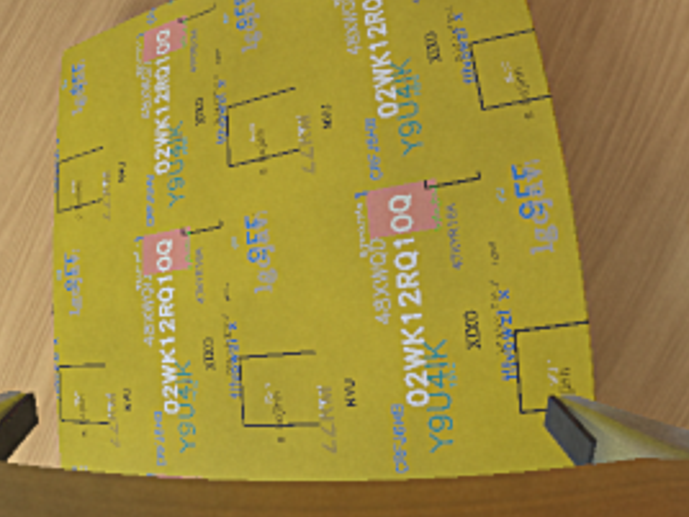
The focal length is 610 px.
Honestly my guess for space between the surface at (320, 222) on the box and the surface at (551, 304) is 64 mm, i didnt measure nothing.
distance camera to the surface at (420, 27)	209 mm
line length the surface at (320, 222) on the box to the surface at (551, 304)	85 mm
